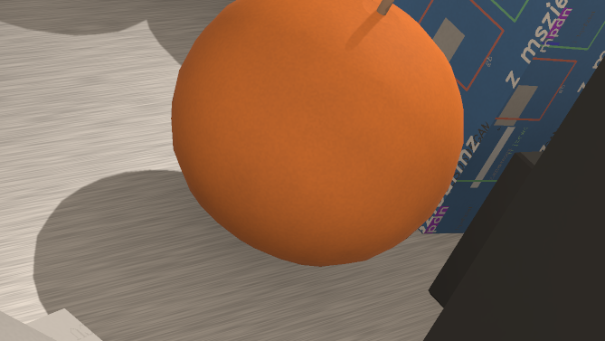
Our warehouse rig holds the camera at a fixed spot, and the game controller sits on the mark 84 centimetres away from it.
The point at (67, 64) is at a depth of 60.2 centimetres.
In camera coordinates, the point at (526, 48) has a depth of 59.7 centimetres.
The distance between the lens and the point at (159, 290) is 53.1 centimetres.
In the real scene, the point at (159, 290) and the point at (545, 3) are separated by 13.2 centimetres, point to point.
